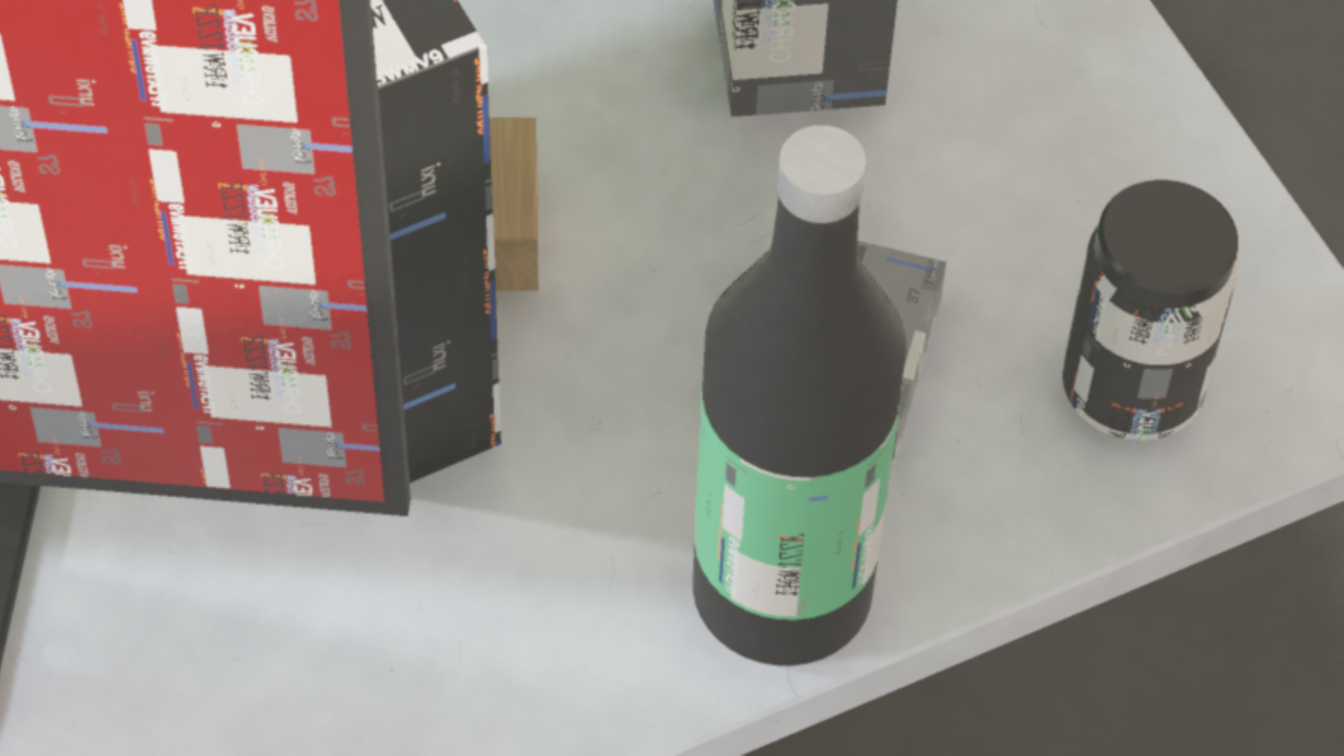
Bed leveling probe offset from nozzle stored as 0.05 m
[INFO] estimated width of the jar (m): 0.06
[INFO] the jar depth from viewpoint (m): 1.4
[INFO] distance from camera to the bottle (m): 1.26
